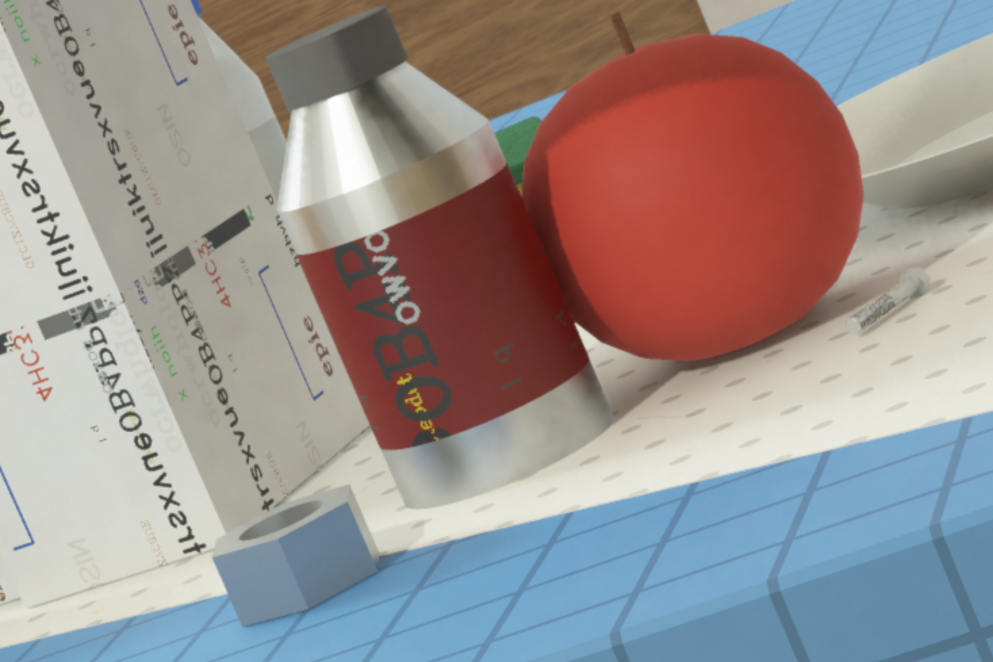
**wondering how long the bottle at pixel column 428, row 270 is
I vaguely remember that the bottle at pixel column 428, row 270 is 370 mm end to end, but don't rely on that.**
Along its longest axis, the bottle at pixel column 428, row 270 measures 110 mm.

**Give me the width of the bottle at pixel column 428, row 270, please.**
The physical width of the bottle at pixel column 428, row 270 comes out to 51 mm.

